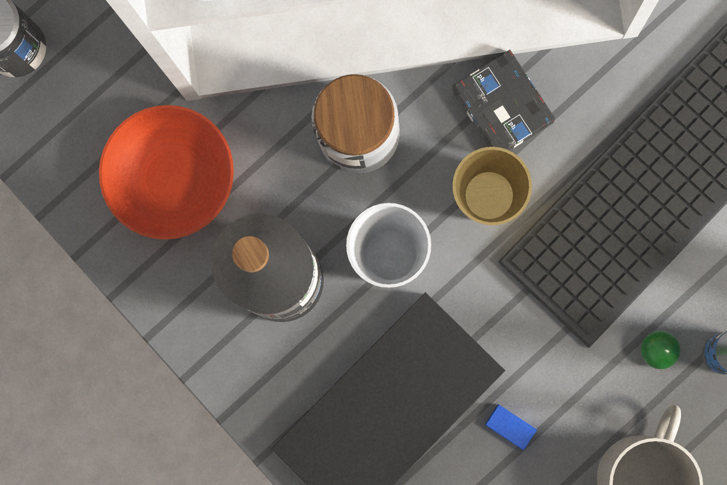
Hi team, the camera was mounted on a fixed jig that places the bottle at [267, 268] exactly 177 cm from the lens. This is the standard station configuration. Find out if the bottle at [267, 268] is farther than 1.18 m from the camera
Yes
